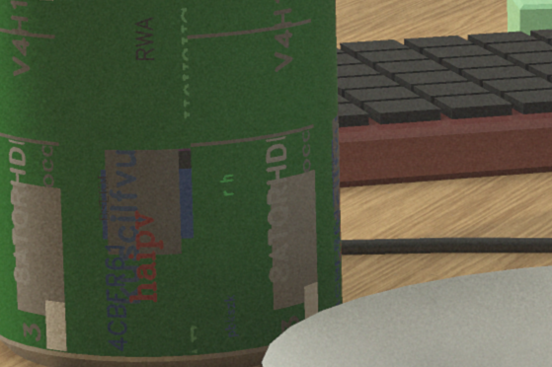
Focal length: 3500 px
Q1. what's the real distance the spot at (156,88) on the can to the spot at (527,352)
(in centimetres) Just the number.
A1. 8.9

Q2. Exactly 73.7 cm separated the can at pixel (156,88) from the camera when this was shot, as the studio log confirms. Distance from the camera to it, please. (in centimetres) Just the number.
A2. 73.7

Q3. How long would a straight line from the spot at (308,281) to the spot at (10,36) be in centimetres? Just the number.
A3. 8.4

